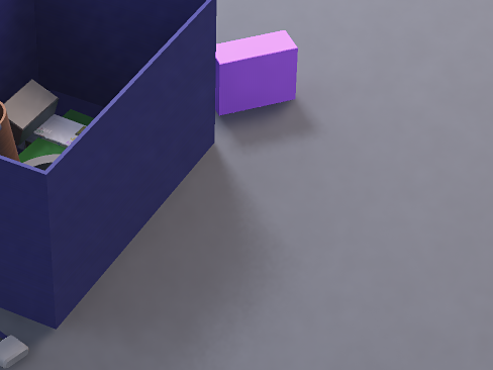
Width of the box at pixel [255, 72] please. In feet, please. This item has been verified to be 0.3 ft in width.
0.3
